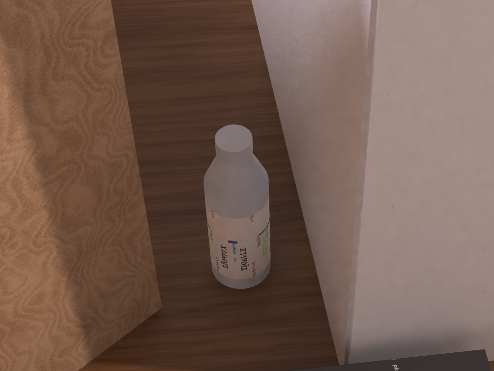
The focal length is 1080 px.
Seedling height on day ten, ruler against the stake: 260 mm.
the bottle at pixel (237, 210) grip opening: 53 mm
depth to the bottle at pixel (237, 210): 892 mm
